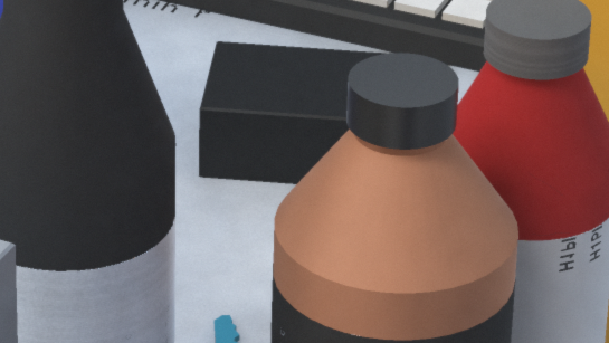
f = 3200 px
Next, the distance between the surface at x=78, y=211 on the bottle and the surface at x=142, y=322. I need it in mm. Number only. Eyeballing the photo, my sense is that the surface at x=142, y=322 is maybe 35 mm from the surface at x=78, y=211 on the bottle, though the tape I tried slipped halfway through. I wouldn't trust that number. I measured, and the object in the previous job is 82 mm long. 45
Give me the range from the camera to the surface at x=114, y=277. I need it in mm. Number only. 856
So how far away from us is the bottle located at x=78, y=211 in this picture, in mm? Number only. 842
